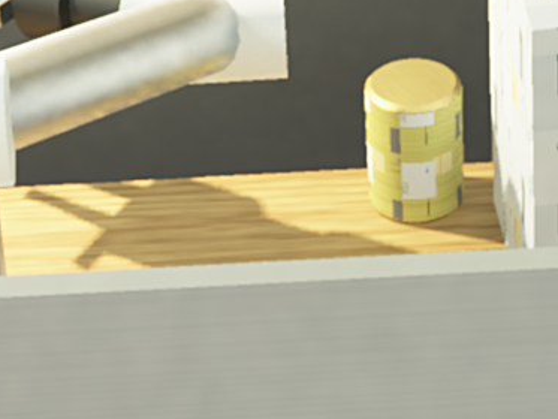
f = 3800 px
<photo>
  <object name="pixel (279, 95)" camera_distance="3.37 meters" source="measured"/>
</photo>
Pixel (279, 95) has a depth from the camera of 3.37 meters.
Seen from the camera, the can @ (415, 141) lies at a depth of 2.92 meters.
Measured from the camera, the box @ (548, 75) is 2.69 meters away.
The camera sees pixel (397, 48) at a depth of 3.34 meters.
